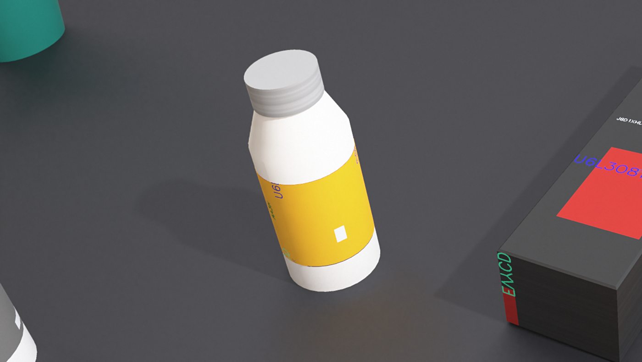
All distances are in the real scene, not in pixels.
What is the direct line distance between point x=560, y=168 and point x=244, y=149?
Roughly 175 mm in a straight line.
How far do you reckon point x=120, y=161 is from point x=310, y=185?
About 198 mm.
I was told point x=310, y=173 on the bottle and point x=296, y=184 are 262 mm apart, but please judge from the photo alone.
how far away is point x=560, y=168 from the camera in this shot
The camera is 433 mm from point x=560, y=168.
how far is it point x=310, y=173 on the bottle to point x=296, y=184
roughly 8 mm
